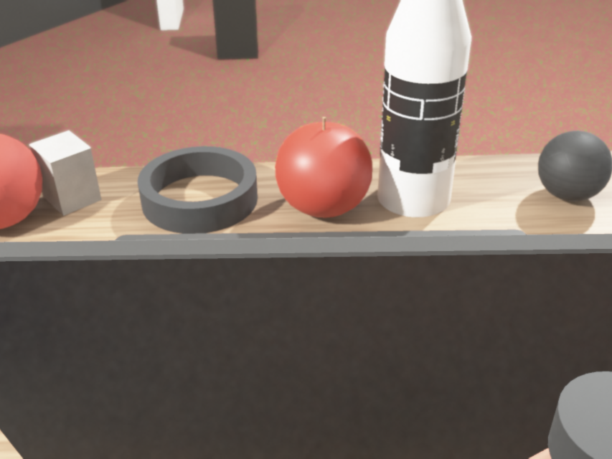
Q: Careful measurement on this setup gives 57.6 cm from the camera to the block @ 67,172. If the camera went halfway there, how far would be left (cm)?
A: 28.8 cm
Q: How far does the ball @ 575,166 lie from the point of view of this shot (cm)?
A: about 56.5 cm
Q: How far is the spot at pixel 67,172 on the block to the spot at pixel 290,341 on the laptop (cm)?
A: about 36 cm
